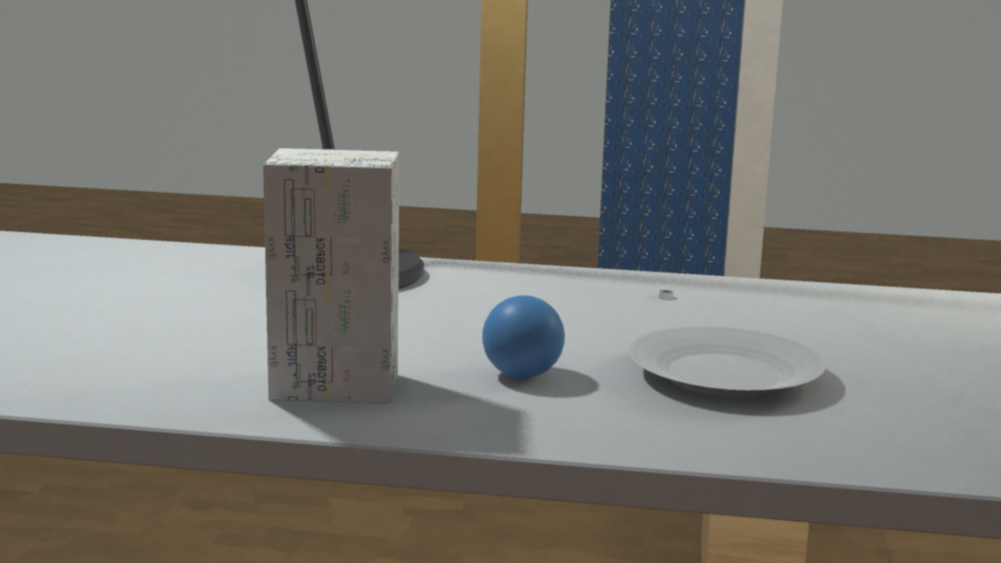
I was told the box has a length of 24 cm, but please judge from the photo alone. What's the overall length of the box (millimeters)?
189
